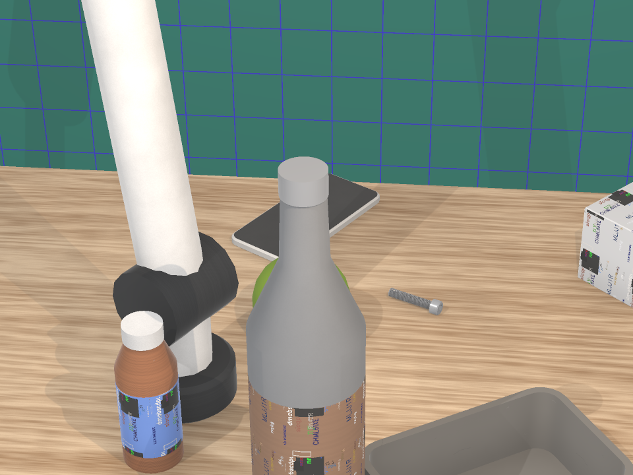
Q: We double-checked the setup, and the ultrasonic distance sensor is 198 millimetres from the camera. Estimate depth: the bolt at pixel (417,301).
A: 1279 millimetres
